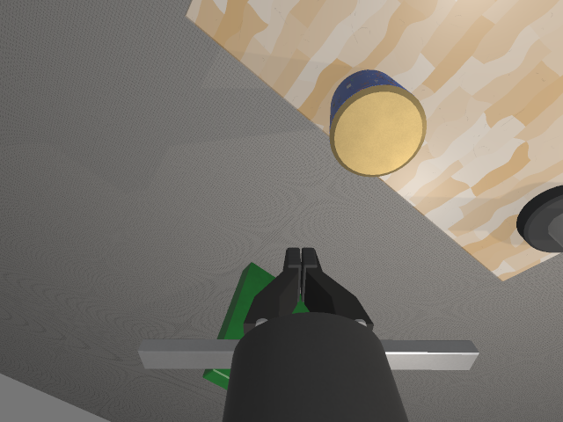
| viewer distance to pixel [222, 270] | 1464 millimetres. |
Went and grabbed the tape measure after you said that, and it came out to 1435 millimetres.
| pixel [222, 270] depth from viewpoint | 1435 millimetres. |
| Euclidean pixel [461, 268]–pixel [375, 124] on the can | 1251 millimetres. |
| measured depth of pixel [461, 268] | 1194 millimetres. |
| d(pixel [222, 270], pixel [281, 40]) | 1286 millimetres. |
